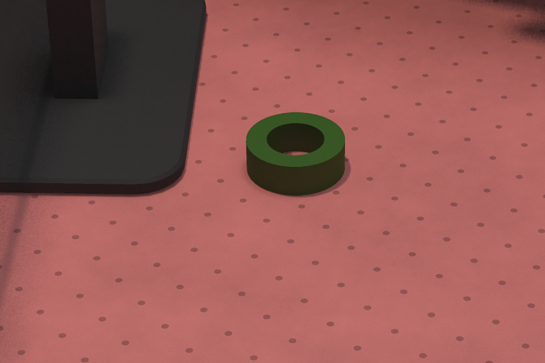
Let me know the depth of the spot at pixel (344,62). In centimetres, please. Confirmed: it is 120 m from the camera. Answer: 120 m can't be right. It looks like about 116.9 cm.
